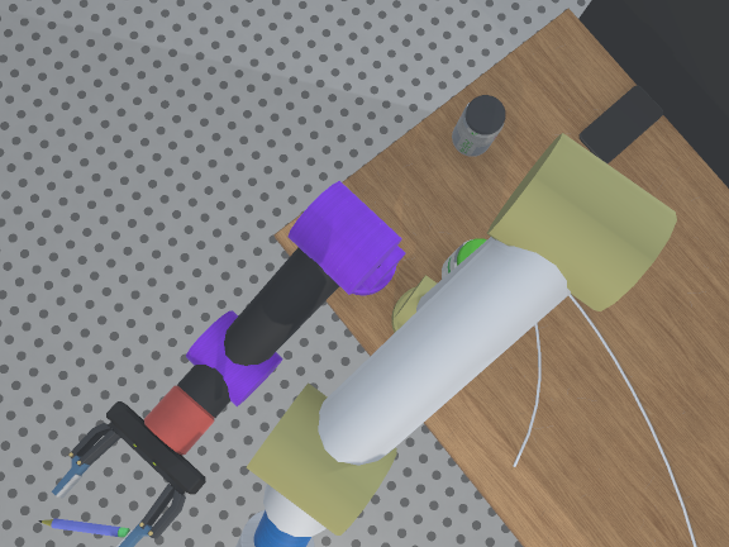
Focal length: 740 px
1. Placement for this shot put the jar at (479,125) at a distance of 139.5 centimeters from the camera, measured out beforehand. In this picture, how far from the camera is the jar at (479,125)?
139.5 centimeters
